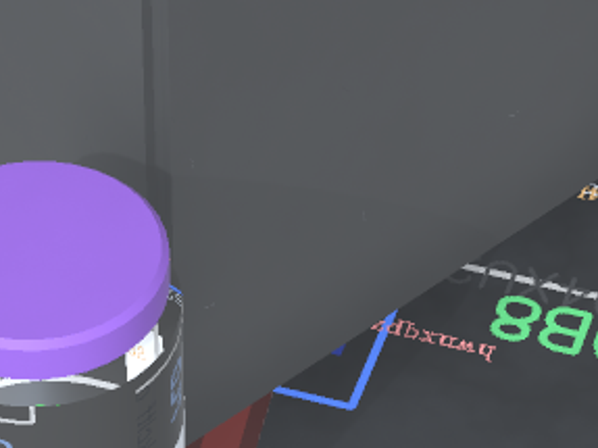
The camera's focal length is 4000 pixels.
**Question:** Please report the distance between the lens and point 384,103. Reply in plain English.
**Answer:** The scene depth at point 384,103 is 1170 millimetres.

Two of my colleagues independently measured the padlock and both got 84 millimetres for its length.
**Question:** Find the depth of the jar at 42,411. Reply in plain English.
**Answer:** The scene depth at the jar at 42,411 is 1055 millimetres.

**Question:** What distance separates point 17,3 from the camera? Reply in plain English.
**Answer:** Measured from the camera, point 17,3 is 1127 millimetres away.

